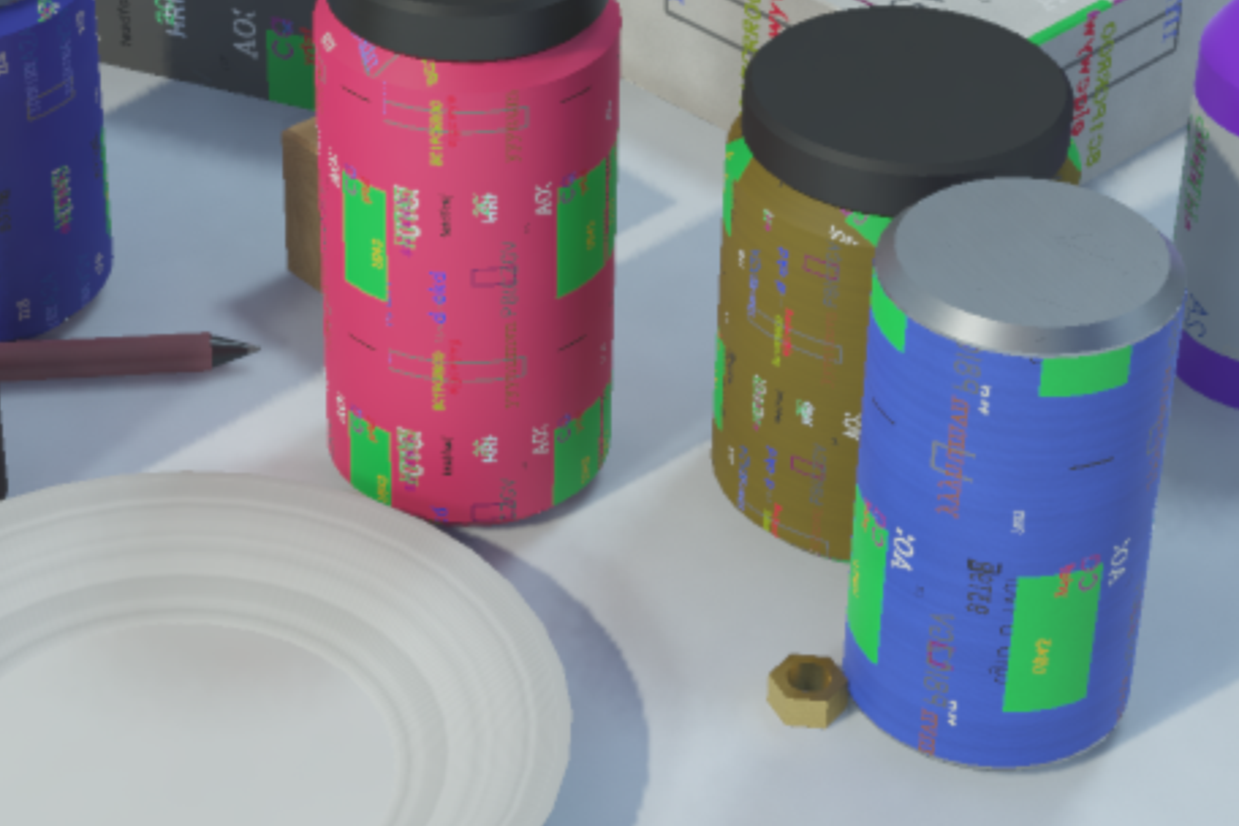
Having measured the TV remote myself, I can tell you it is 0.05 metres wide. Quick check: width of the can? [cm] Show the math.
Depth ~ 72.5 cm
Opposite edges: (860, 456), (1154, 492)
Size in the image = sqrt((1154 - 860)**2 + (492 - 456)**2) = 296 px
Focal length ~ 3330 px
Real size = depth * size in the image / focal length = 72.5 * 296 / 3330 = 6.4 cm
